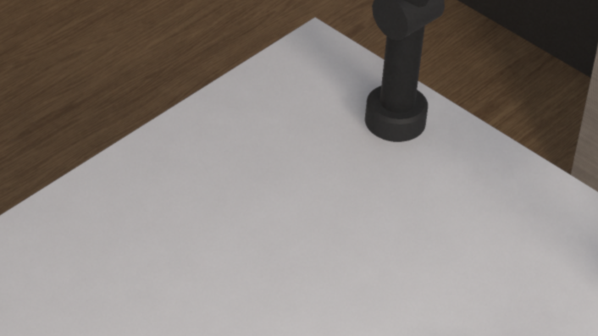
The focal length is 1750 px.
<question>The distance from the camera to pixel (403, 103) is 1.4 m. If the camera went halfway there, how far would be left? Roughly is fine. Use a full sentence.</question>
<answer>That comes to 0.7 m.</answer>
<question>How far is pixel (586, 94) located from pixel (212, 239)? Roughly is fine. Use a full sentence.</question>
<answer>The straight-line distance between pixel (586, 94) and pixel (212, 239) is 1.2 m.</answer>
